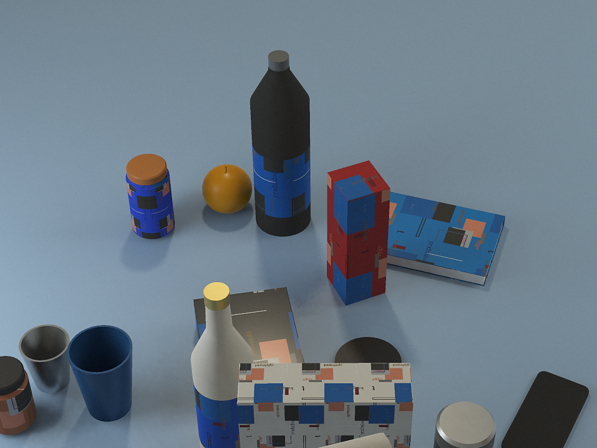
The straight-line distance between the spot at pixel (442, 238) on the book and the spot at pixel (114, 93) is 0.69 m.
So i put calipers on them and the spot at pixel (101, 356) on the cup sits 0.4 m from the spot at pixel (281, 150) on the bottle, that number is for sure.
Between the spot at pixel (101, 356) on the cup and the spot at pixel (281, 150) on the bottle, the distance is 0.4 m.
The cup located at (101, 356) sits 1.65 m from the camera.
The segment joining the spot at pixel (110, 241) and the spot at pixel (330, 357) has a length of 0.42 m.
